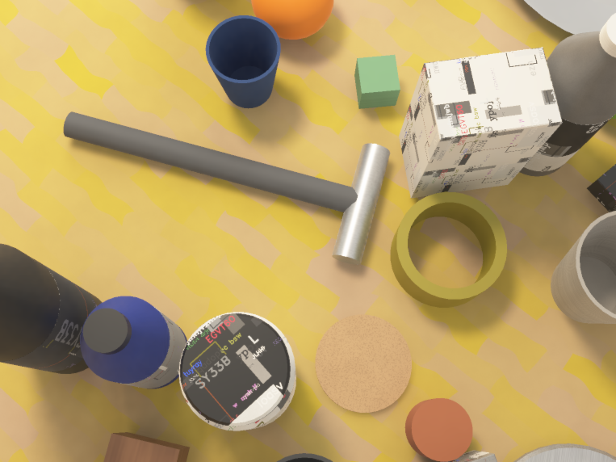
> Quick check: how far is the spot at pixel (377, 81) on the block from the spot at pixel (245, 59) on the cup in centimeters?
Approximately 13.2 cm
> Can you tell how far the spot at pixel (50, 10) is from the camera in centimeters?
Approximately 75.1 cm
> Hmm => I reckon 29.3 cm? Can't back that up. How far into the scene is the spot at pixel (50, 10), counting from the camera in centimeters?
Approximately 75.1 cm
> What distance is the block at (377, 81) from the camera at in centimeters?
Approximately 69.6 cm
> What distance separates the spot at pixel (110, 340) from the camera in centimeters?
Approximately 50.1 cm
